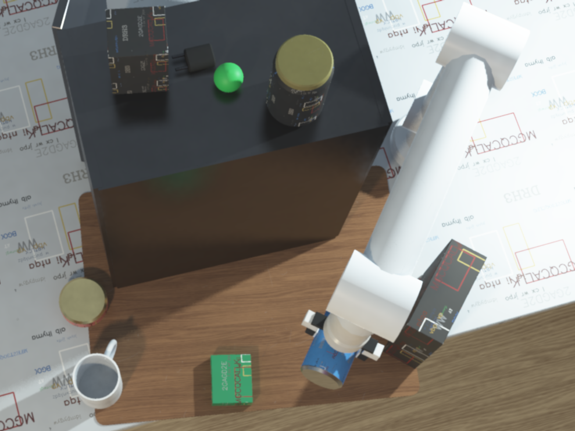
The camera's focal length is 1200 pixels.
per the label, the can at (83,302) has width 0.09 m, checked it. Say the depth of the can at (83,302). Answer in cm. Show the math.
Physical span = 9.0 cm (from the question)
Endpoints: (60, 309), (106, 294)
Apparent span = sqrt((106 - 60)^2 + (309 - 294)^2) = 48 px
Depth = focal length * physical span / apparent span = 1200 * 9.0 / 48 = 225.0 cm
